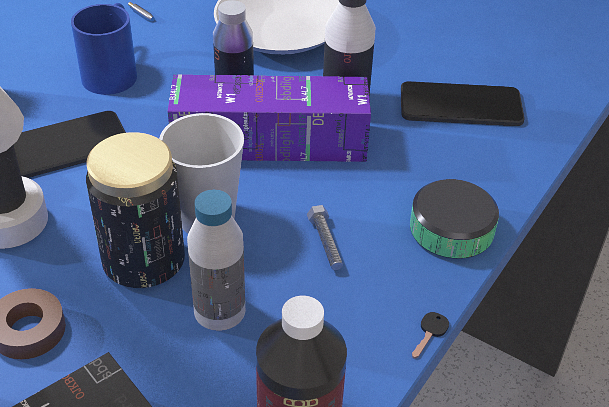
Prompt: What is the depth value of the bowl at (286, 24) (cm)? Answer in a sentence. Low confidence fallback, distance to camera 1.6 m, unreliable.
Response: In camera coordinates, the bowl at (286, 24) has a depth of 117.6 cm.

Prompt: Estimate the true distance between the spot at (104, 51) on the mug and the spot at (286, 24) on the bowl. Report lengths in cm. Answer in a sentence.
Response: The 3D distance between the spot at (104, 51) on the mug and the spot at (286, 24) on the bowl comes to 26 cm.

